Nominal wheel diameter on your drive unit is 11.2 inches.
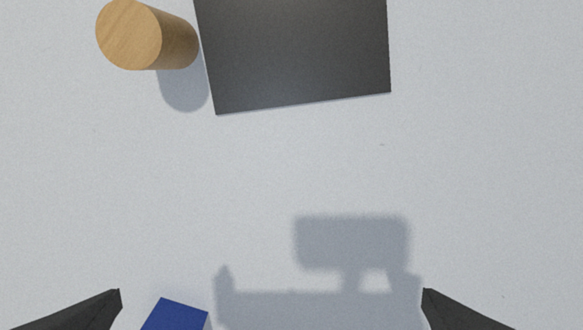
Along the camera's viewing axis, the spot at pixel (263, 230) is 9.3 inches out.
